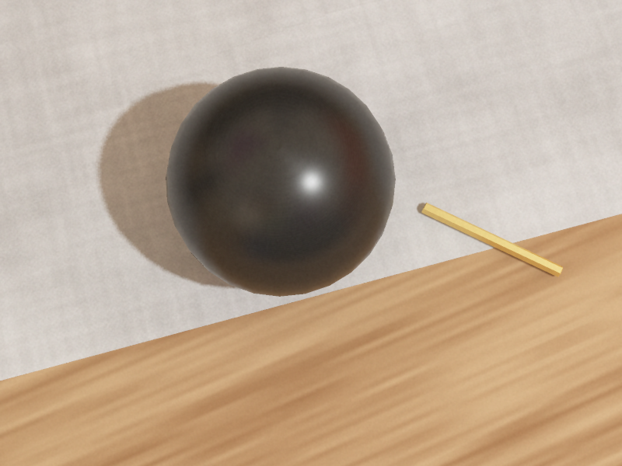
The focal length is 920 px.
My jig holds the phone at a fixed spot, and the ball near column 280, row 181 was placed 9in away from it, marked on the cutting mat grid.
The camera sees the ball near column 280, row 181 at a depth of 9in.
